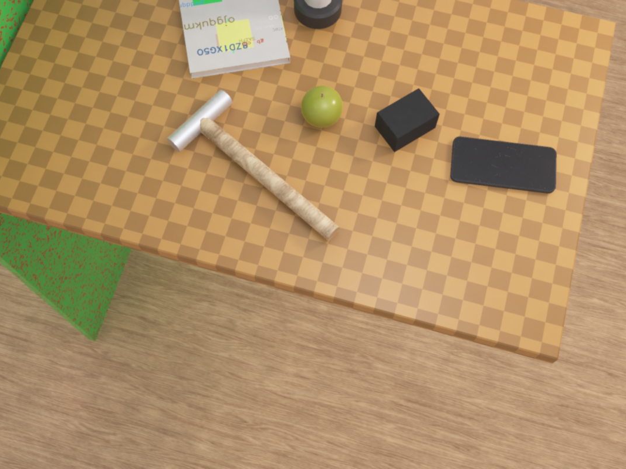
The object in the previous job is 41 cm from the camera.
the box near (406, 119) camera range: 111.7 cm
